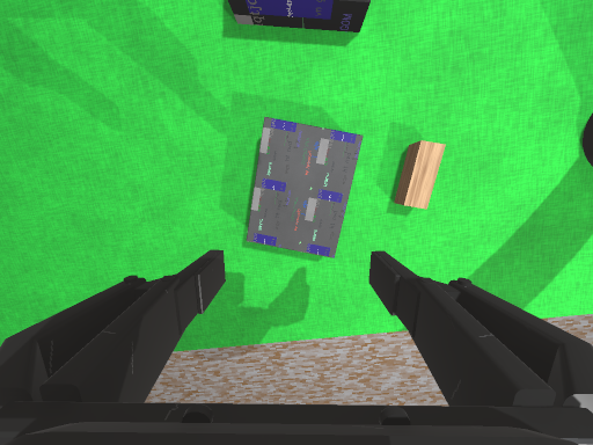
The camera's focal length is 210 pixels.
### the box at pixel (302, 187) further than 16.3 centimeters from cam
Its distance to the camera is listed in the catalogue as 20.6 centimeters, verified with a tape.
Yes

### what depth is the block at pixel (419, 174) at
About 21.1 centimeters

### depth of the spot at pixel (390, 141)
About 23 centimeters

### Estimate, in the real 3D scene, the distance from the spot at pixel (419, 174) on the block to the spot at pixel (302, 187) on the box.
About 11.9 centimeters

